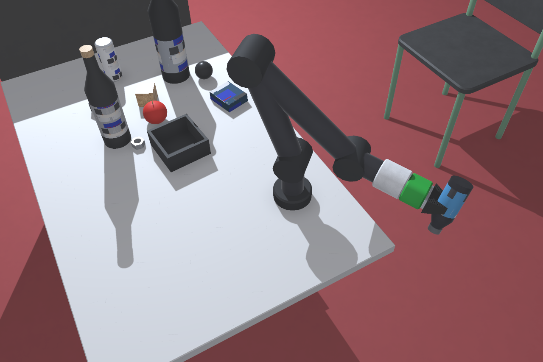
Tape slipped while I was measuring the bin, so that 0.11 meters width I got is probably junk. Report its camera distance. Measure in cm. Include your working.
Real span ≈ 13.3 cm
Endpoints: (156, 152), (201, 131)
Apparent span = √((201 - 156)² + (152 - 131)²) = 50 px
Focal length ≈ 500 px
Distance from the camera = focal length × real span / apparent span = 500 × 13.3 / 50 = 133.0 cm
